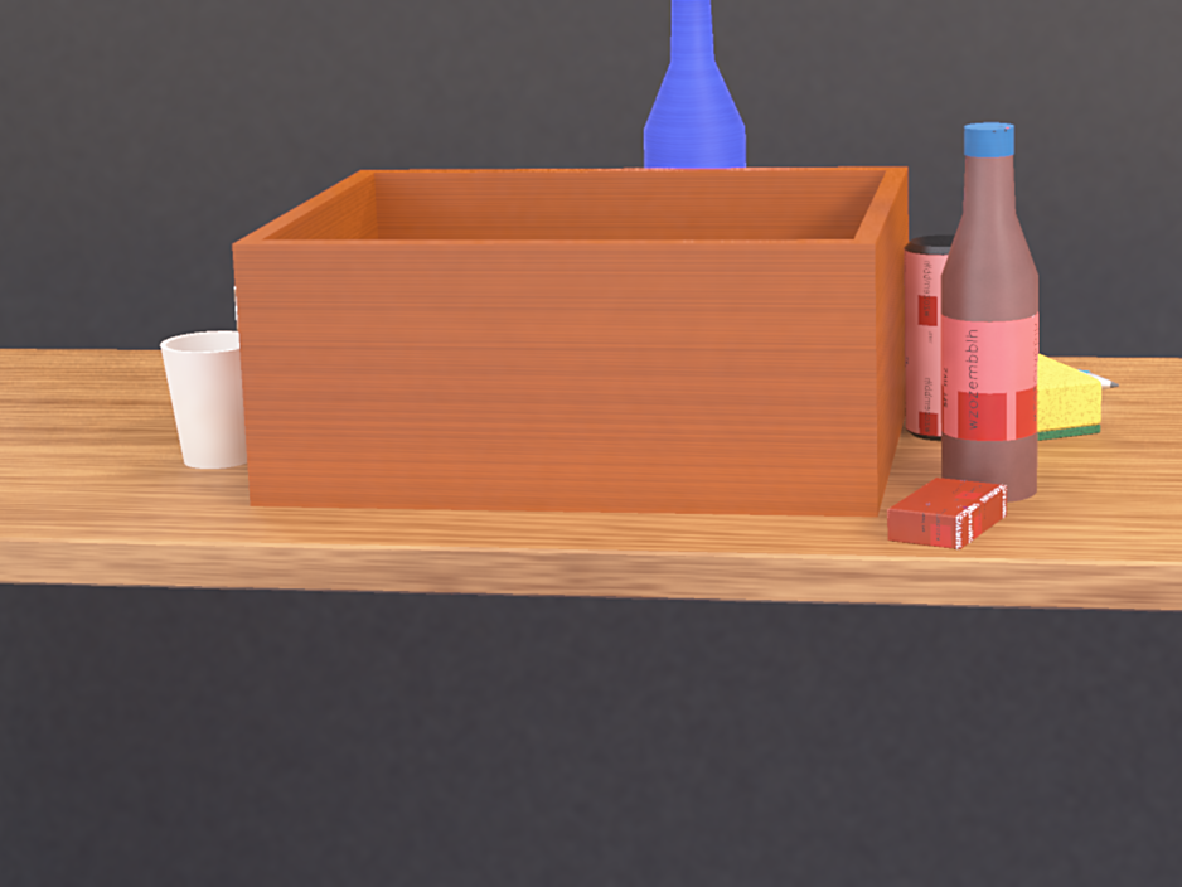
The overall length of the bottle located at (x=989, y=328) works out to 0.2 m.
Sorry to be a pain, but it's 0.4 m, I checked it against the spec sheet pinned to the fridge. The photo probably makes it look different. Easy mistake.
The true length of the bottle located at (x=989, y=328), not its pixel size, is 0.4 m.
